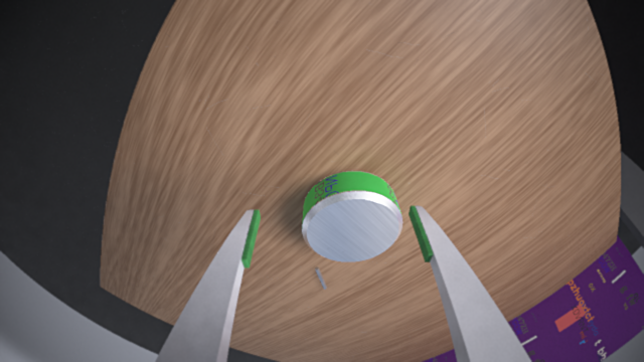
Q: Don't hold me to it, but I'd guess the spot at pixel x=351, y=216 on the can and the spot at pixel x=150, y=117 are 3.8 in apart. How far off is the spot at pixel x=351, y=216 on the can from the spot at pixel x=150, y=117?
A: 7.3 in.
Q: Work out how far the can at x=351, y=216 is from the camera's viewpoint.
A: 8 in.
